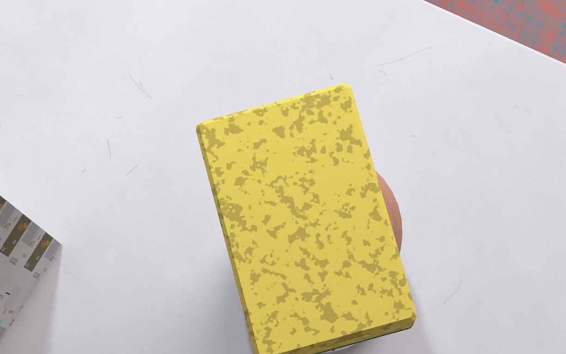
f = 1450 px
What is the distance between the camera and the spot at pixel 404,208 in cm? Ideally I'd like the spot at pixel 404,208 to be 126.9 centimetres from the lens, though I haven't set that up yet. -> 77.8
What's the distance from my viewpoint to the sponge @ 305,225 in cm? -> 60.1
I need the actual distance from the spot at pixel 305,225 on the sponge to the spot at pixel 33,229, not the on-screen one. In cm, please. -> 17.7
